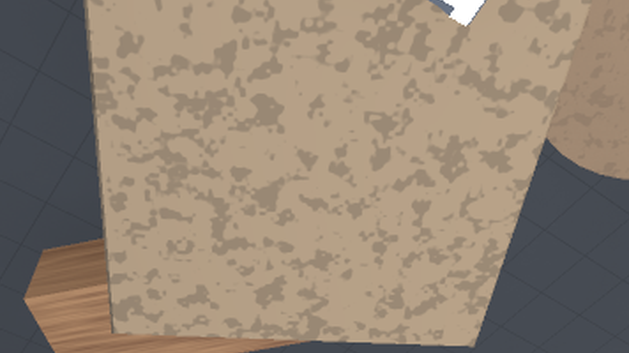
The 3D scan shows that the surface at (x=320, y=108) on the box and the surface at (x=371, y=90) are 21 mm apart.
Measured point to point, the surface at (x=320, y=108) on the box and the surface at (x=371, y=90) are 21 mm apart.
